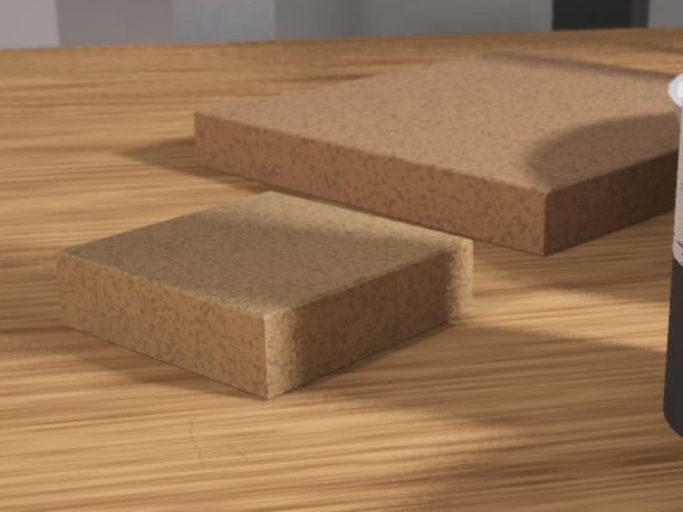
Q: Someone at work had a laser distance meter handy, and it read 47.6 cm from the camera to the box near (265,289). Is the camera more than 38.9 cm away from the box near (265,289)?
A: yes
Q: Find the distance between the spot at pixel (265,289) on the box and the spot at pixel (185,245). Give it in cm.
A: 6.1
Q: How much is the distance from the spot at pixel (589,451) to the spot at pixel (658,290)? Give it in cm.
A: 15.4
